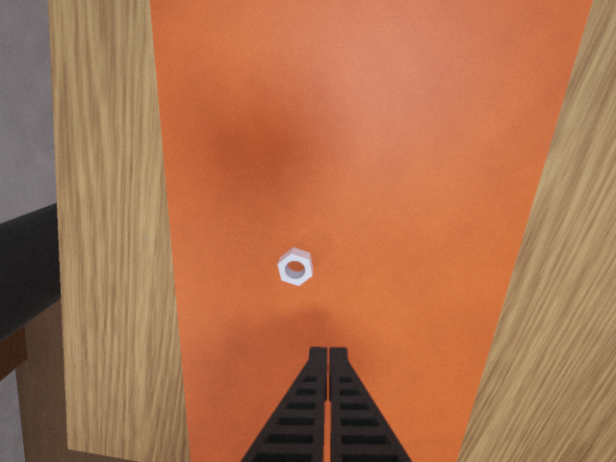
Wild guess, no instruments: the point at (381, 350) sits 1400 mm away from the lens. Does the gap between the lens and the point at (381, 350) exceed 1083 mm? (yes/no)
no
